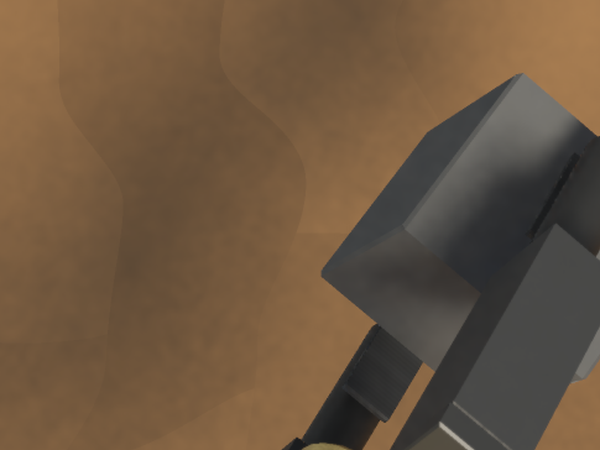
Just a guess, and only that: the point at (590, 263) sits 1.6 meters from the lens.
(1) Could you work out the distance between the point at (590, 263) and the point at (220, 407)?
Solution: 0.265 meters
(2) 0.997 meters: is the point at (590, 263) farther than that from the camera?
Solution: No
